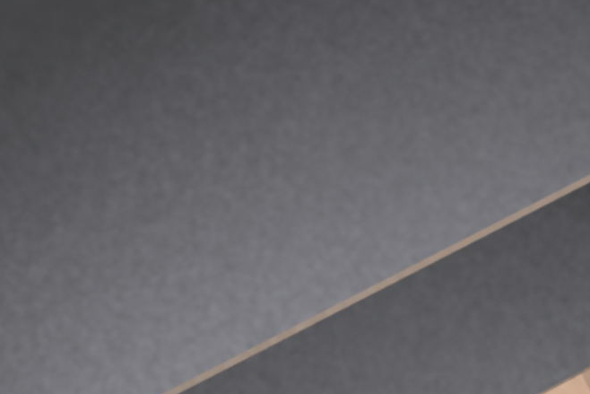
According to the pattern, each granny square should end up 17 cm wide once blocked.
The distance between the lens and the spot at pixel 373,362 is 67.4 cm.
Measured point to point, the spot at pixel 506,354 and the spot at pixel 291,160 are 26.7 cm apart.
